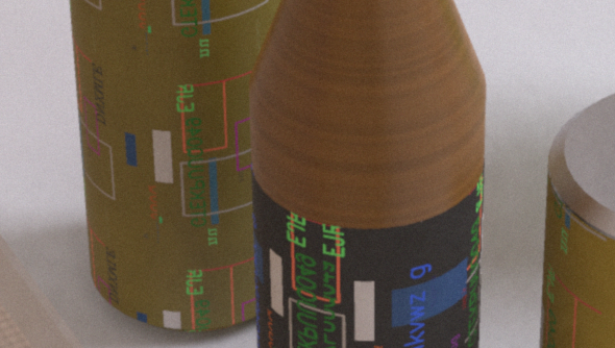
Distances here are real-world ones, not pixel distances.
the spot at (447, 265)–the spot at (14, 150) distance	9.8 inches.
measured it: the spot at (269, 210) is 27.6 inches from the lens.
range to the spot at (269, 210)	27.6 inches.
